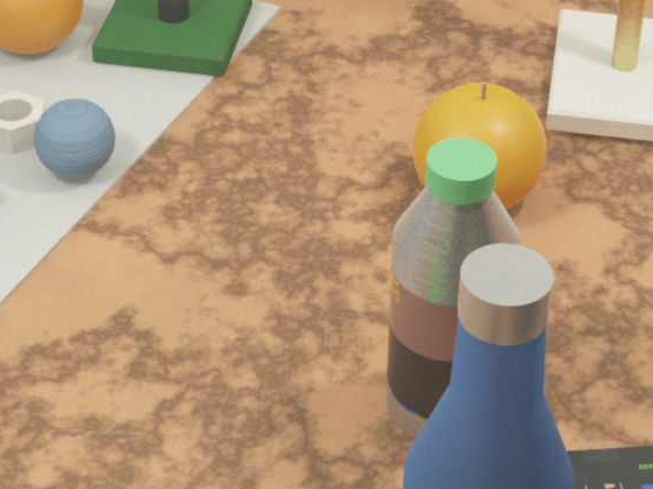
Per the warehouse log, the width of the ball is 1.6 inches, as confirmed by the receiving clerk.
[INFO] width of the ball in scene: 1.6 inches
